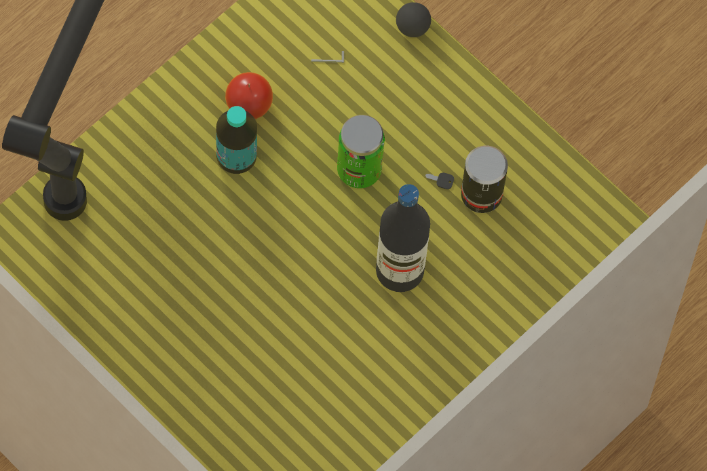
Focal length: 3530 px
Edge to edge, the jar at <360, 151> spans 0.07 m.
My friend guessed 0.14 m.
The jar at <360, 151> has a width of 0.07 m.
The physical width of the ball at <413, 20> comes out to 0.06 m.
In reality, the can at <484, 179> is 0.06 m wide.
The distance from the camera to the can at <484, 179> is 5.46 m.
